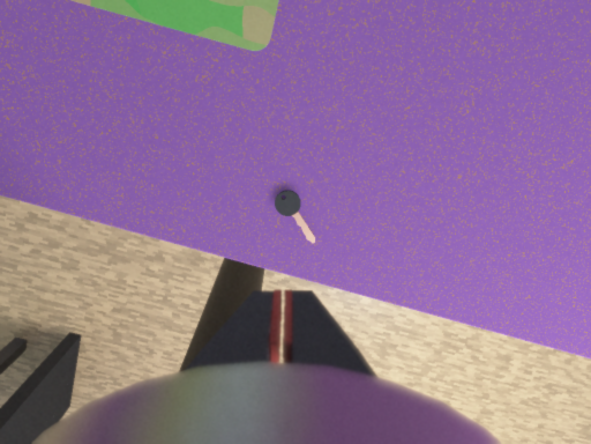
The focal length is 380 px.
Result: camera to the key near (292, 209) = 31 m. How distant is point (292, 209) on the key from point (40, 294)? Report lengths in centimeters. roughly 137.4 cm
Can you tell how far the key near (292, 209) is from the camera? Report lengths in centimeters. 31 m can't be right. It looks like about 31 cm.
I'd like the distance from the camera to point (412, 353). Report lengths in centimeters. roughly 143 cm
